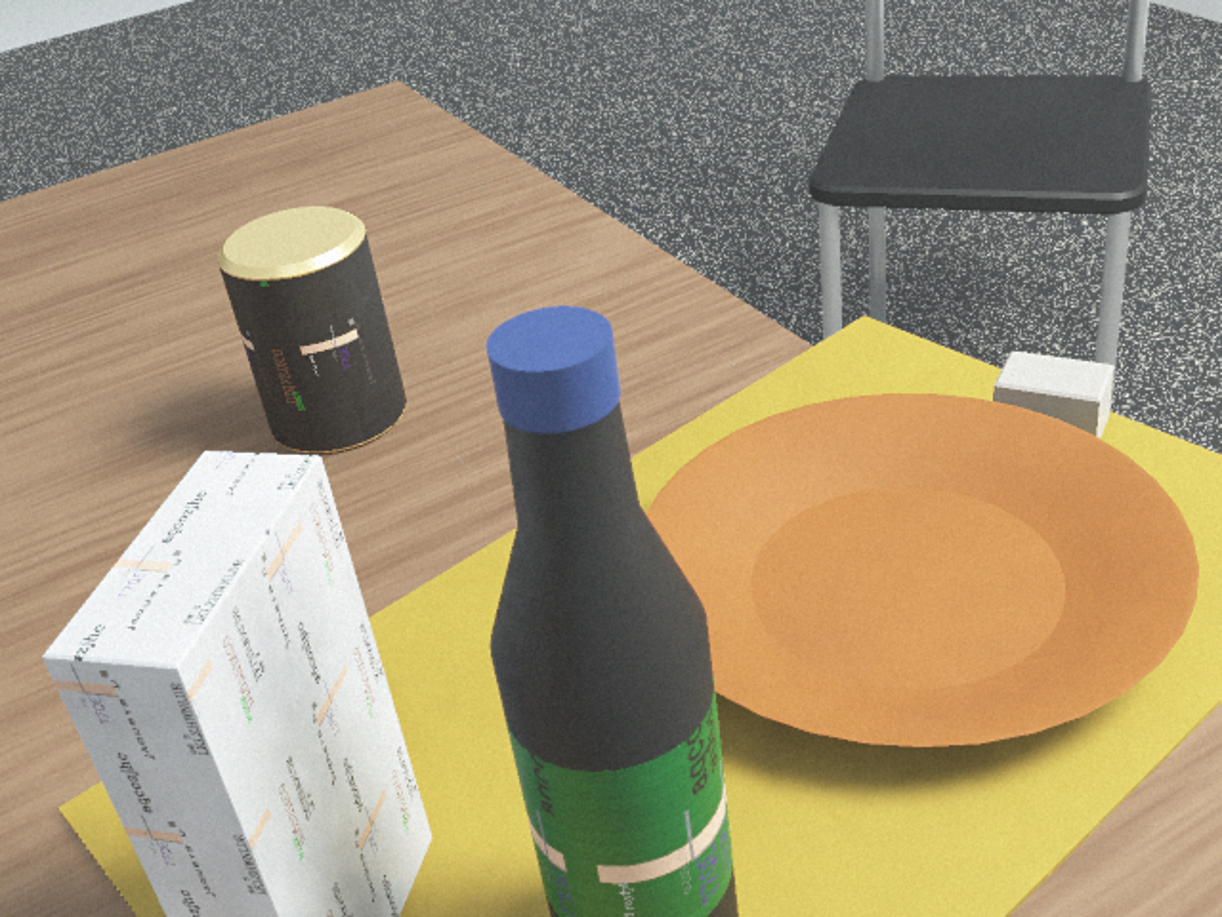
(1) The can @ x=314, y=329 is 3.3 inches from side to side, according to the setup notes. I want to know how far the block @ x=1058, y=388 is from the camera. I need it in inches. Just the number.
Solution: 29.7
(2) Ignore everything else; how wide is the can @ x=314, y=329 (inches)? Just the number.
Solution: 3.3
